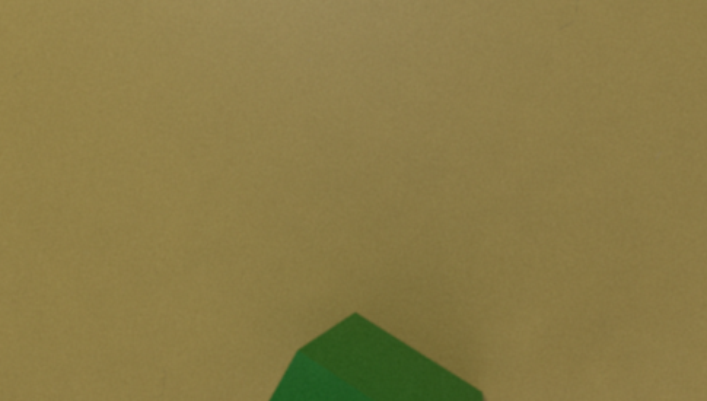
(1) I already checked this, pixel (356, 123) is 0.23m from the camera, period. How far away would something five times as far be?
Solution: 1.15m
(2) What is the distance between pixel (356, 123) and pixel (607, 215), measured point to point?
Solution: 0.113m
